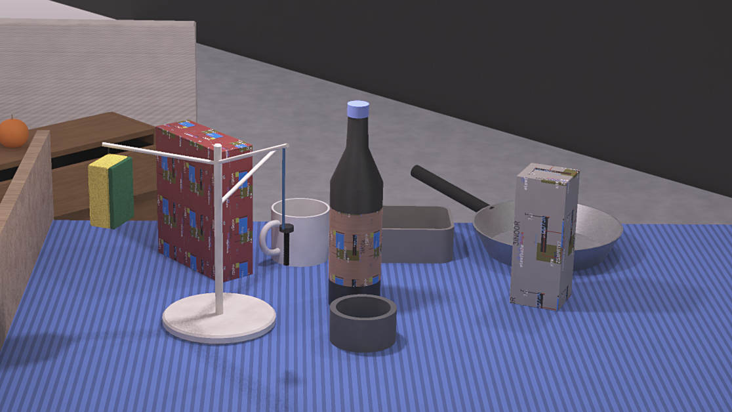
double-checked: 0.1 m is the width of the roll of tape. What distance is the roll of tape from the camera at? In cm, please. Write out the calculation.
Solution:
Actual size: about 10.0 cm (as stated)
Opposite edges: (330, 323), (395, 323)
Size in pixels = 395 - 330 = 65 px
Focal length: about 1650 px
Distance = focal length * actual size / size in pixels = 1650 * 10.0 / 65 = 253.8 cm
